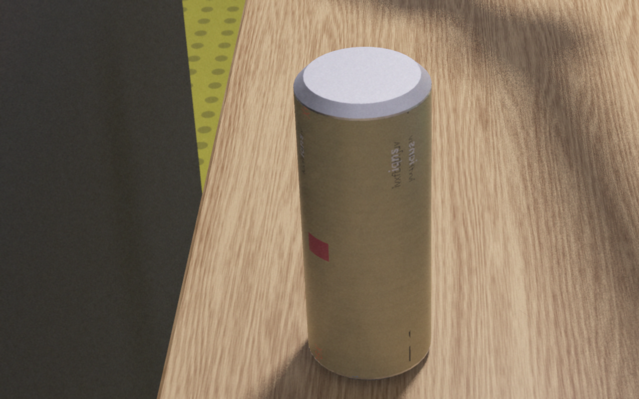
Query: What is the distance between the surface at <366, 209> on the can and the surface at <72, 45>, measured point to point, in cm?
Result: 46.6cm
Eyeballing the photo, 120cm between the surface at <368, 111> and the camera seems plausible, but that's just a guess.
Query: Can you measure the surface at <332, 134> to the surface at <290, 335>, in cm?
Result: 12.8cm
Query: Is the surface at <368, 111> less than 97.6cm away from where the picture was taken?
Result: yes
